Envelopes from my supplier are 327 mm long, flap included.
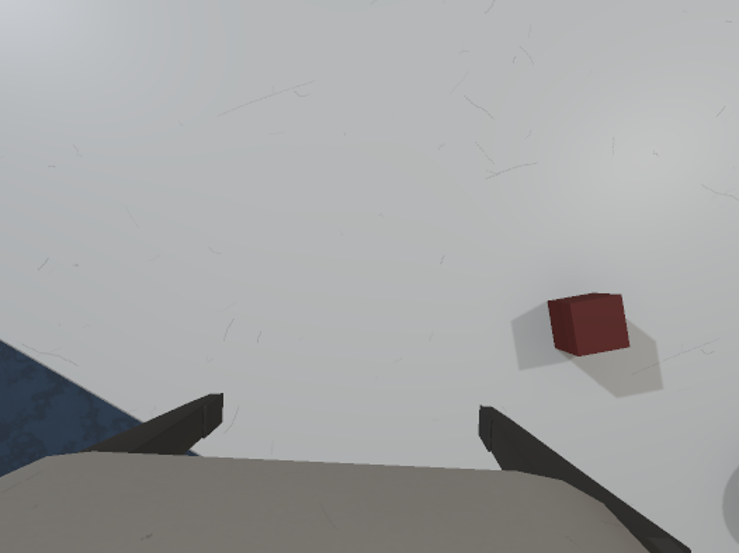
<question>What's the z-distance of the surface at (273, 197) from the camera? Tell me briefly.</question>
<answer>The surface at (273, 197) has a depth from the camera of 271 mm.</answer>
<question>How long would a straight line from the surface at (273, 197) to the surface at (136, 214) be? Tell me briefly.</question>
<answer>As the crow flies, the surface at (273, 197) to the surface at (136, 214) is 82 mm.</answer>
